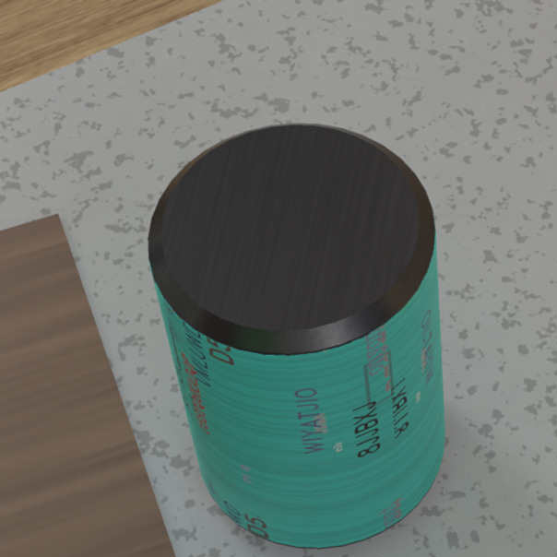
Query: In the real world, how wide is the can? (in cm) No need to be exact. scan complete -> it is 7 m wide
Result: It looks closer to 7 centimeters, so I'd double-check that 7 m.
